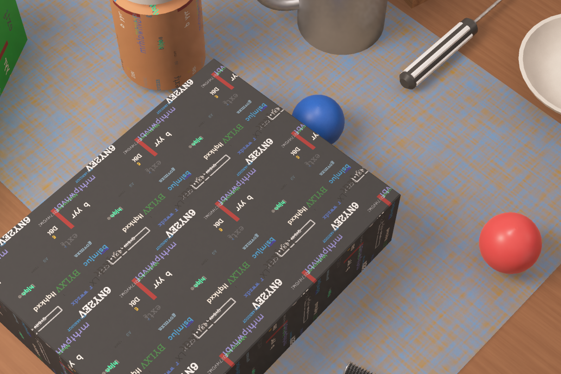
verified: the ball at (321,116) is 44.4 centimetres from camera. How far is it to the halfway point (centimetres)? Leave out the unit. 22.2
